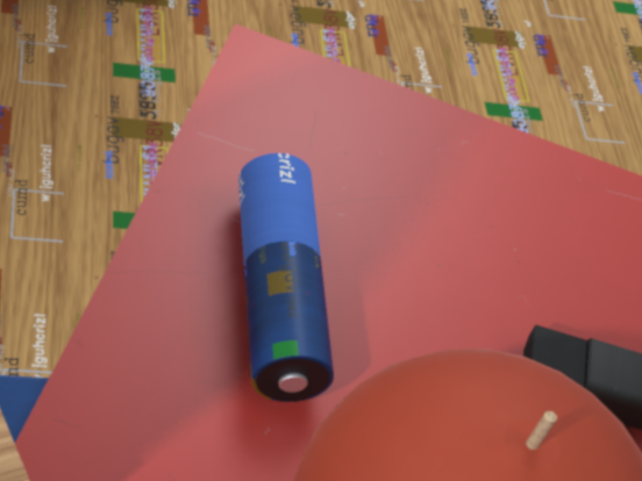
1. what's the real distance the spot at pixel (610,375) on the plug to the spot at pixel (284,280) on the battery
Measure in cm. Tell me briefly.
9 centimeters
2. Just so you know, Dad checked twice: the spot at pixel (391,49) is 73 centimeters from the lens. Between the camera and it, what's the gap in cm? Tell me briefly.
The camera is 73 centimeters from the spot at pixel (391,49).
